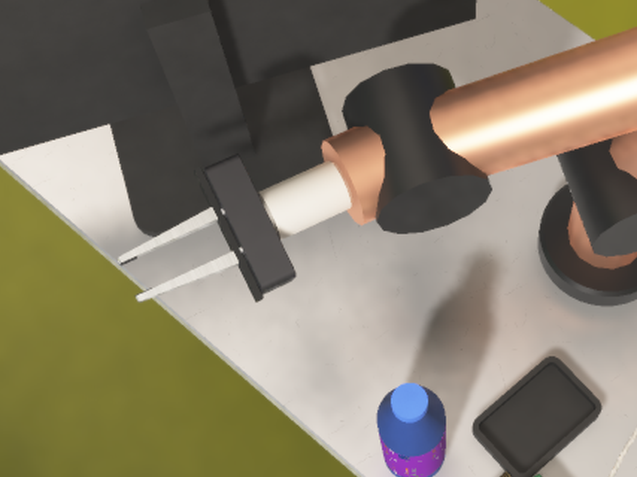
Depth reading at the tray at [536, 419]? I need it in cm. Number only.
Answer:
117.4
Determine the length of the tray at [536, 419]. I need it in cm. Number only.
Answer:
11.2
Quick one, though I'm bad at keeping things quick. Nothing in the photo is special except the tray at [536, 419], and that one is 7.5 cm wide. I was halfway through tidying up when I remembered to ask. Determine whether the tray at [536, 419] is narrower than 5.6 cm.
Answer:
no
